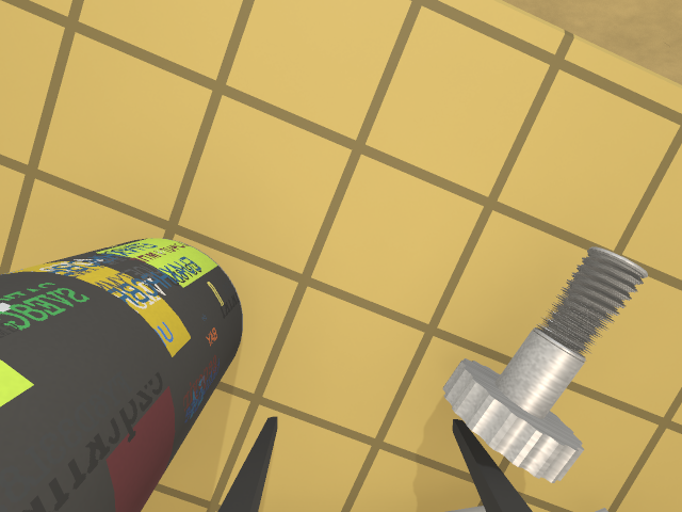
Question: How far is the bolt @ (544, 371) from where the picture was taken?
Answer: 4.2 inches.

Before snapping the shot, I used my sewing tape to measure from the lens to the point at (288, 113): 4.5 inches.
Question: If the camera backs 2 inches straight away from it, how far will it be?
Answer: 6.5 inches.

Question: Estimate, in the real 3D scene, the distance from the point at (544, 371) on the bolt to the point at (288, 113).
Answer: 3.9 inches.

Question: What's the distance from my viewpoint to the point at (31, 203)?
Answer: 4.6 inches.

